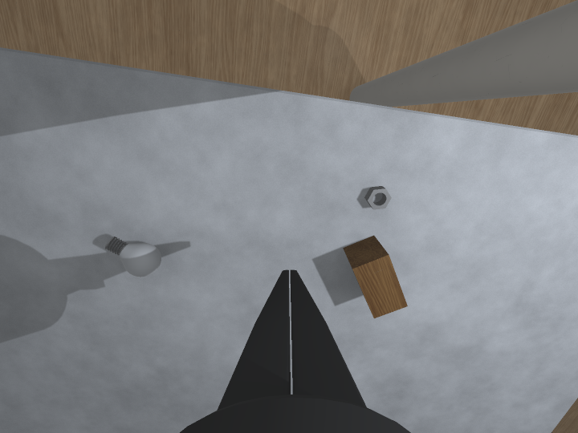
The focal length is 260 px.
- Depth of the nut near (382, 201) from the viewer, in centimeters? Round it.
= 25
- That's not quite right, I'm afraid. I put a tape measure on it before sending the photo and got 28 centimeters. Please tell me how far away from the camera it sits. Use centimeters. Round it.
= 28
